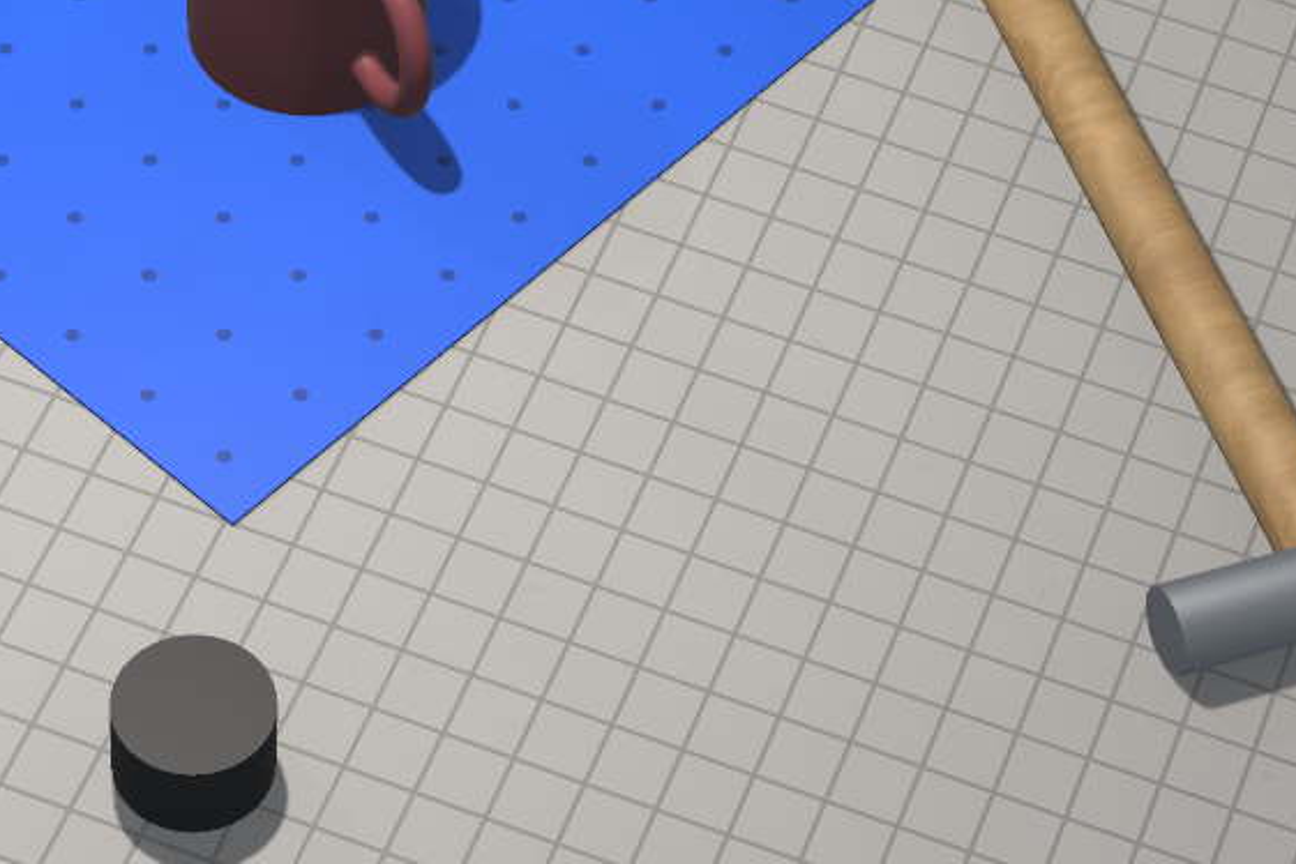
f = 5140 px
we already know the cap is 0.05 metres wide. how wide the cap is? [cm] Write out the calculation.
Real size = 5.0 cm (as stated)
So the width is 5.0 cm.
